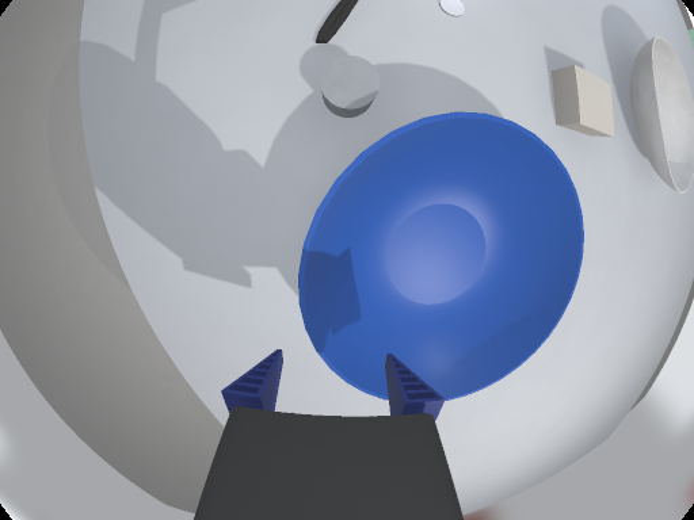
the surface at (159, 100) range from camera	13.8 centimetres
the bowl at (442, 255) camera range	18.7 centimetres
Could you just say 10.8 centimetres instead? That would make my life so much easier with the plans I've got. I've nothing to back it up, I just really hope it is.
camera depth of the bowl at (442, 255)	18.7 centimetres
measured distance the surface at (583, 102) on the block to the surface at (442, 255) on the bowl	17.6 centimetres
